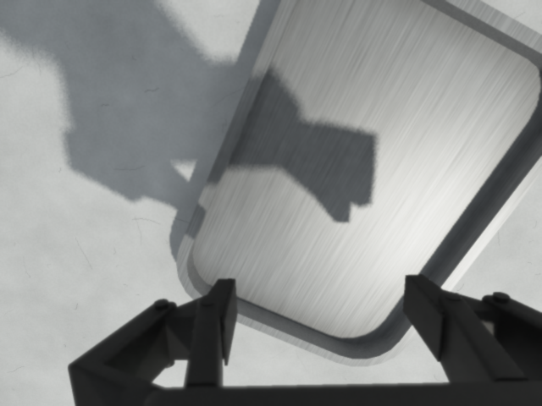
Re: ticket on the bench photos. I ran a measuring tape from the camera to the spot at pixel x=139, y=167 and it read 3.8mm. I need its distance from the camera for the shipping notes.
That 3.8mm doesn't fit this picture. I'd estimate 167mm.
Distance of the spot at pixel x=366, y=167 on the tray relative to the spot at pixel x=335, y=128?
Approx. 24mm
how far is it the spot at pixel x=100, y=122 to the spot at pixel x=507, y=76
Approx. 185mm
